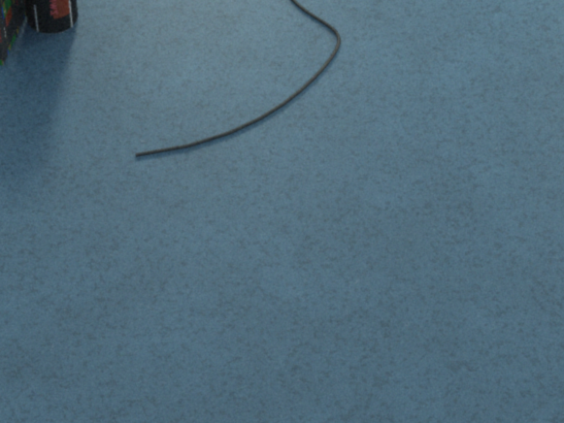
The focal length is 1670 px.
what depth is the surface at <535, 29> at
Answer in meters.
1.7 meters.
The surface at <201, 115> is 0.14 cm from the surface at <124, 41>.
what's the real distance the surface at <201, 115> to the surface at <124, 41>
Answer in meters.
0.14 cm can't be right. It looks like about 0.14 meters.
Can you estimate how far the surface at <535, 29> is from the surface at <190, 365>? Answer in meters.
0.55 meters.
